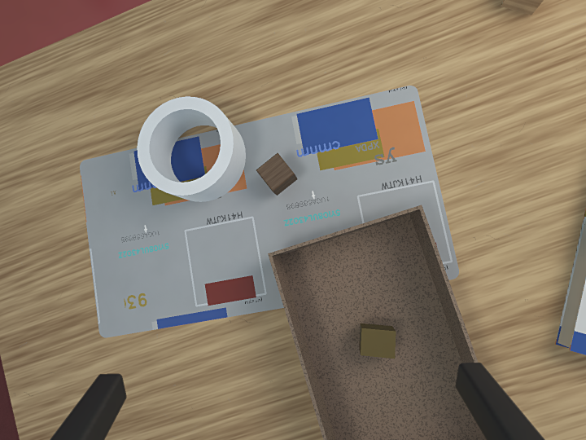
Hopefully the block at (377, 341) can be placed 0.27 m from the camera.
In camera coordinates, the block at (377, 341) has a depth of 0.345 m.
